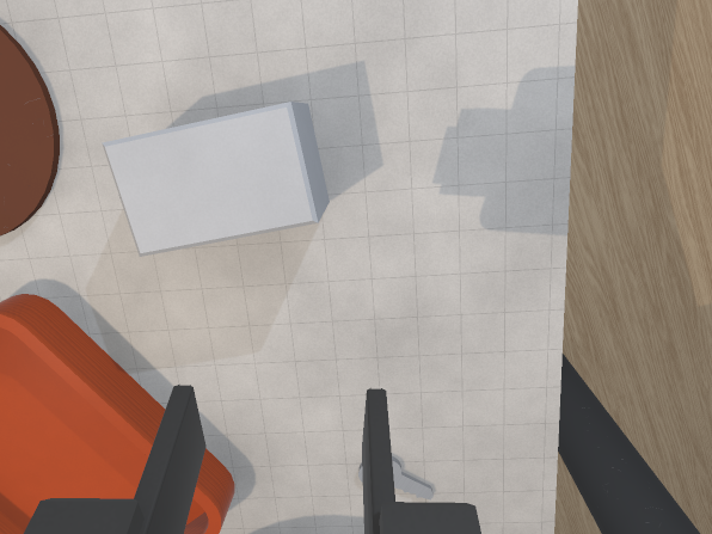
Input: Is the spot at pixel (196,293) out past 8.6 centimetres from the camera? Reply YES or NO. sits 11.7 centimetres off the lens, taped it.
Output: YES
